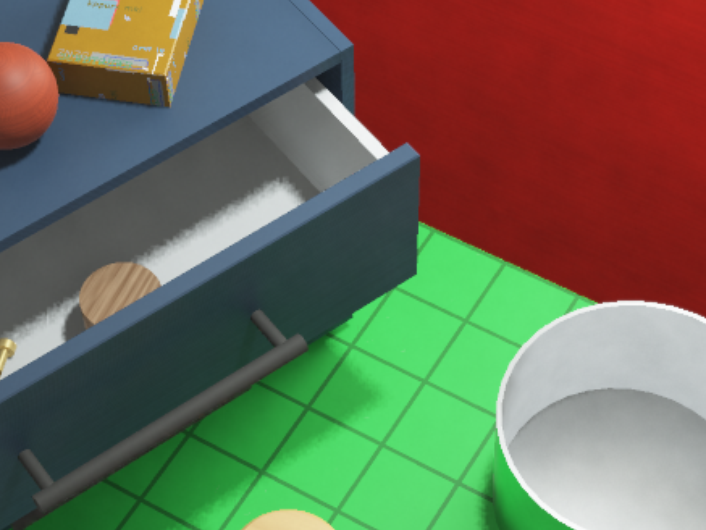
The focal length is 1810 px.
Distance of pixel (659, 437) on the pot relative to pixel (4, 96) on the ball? 480 millimetres
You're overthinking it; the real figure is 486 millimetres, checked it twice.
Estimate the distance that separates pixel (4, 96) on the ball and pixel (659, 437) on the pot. 486 millimetres
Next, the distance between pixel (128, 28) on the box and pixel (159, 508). 321 millimetres
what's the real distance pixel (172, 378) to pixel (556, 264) 665 millimetres
